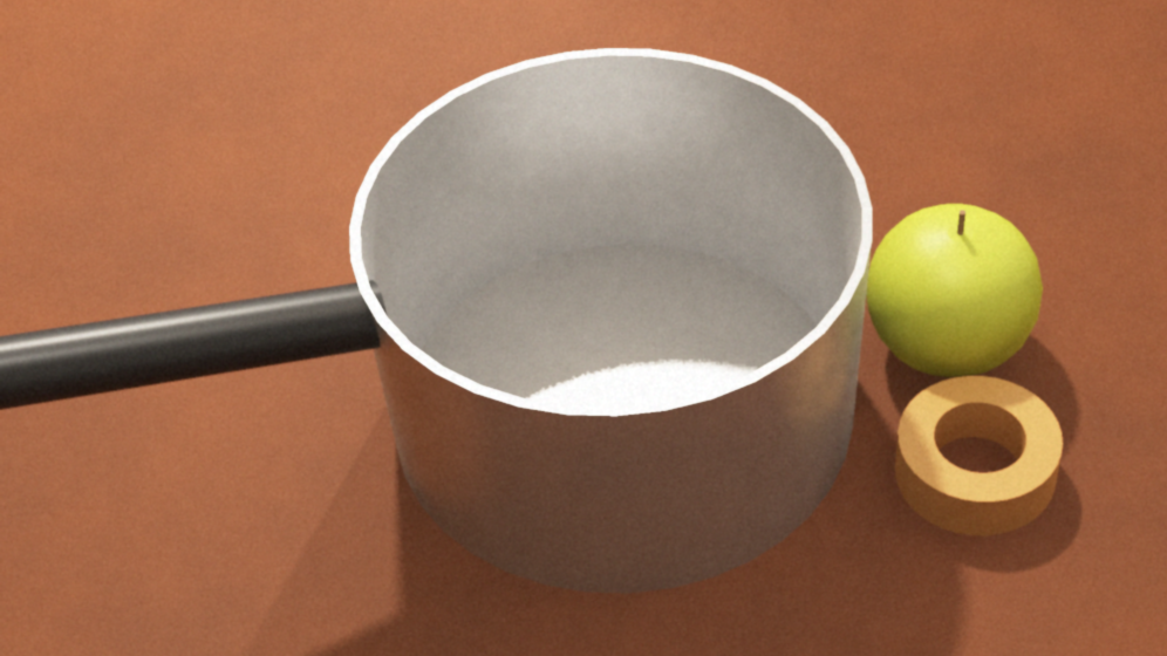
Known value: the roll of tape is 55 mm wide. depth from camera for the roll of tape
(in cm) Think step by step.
True size = 5.5 cm (as stated)
Endpoints: (897, 444), (1058, 467)
Apparent size = √((1058 − 897)² + (467 − 444)²) = 163 px
Focal length ≈ 2120 px
Depth = focal length × true size / apparent size = 2120 × 5.5 / 163 = 71.5 cm
